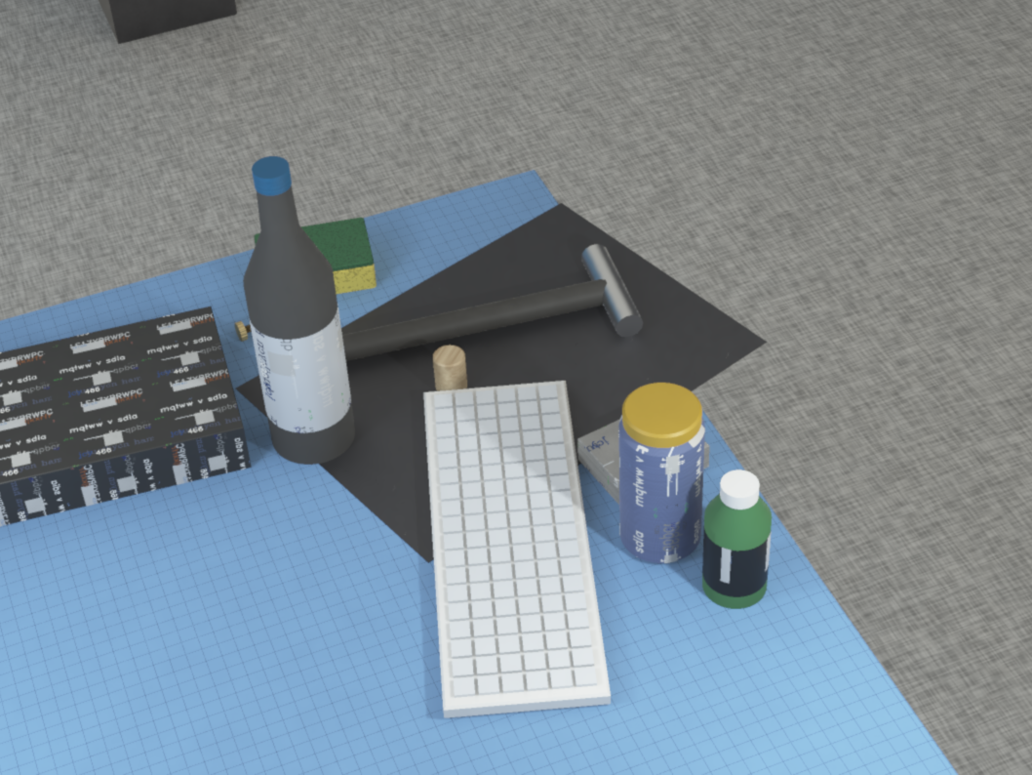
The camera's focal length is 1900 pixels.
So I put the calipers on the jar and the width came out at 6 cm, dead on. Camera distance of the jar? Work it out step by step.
Actual size = 6.0 cm (as stated)
Edges: (619, 472), (702, 472)
Apparent size = 702 − 619 = 83 px
Distance = focal length × actual size / apparent size = 1900 × 6.0 / 83 = 137.3 cm
